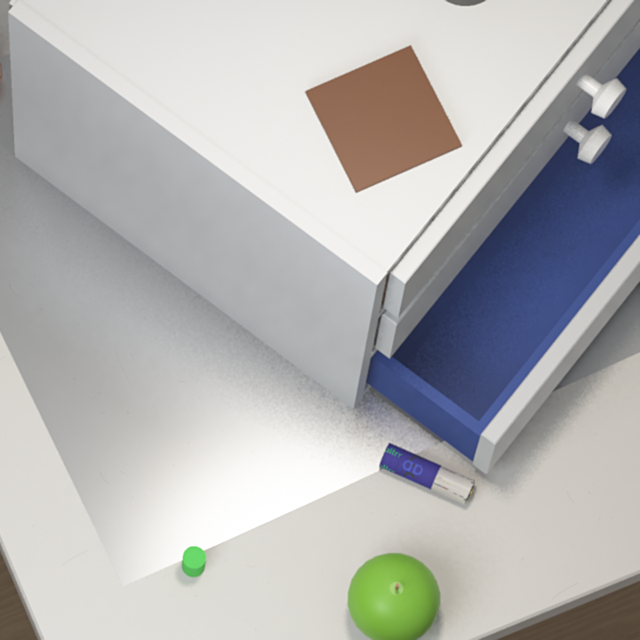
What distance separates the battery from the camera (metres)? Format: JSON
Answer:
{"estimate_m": 3.19}
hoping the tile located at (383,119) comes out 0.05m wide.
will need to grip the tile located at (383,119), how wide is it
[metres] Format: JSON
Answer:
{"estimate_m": 0.08}
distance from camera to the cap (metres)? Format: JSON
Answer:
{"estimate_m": 3.16}
